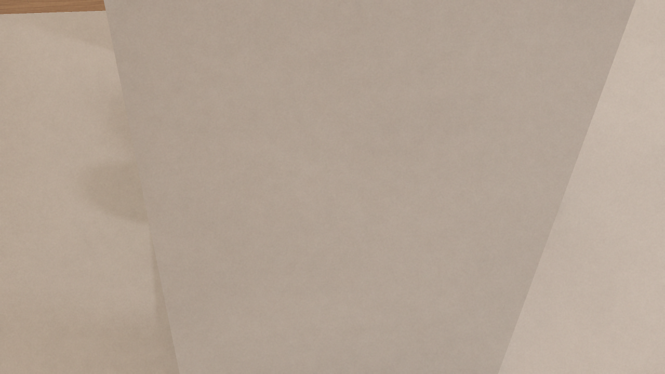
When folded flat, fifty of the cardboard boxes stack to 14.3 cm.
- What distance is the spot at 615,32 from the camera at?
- Approx. 42.8 cm.
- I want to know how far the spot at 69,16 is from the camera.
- Approx. 83.9 cm.
